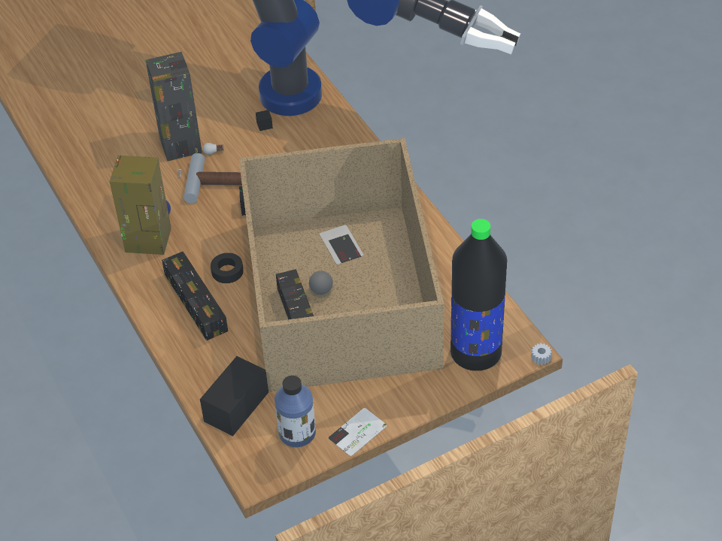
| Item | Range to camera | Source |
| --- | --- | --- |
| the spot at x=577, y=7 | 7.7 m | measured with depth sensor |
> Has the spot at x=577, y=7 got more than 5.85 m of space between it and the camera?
Yes
